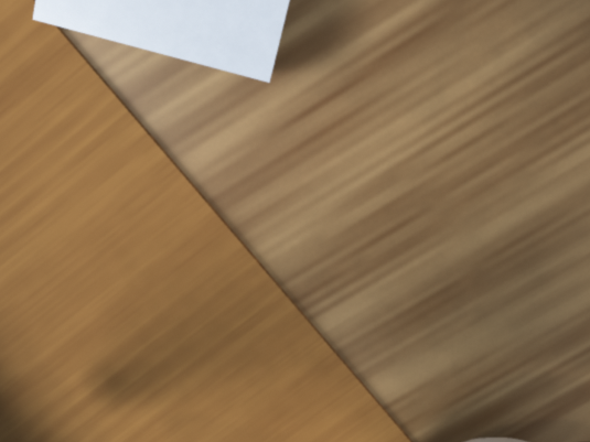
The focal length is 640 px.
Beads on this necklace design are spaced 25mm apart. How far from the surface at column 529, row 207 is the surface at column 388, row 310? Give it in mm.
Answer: 36
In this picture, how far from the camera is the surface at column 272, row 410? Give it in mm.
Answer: 137
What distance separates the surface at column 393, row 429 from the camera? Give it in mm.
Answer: 139
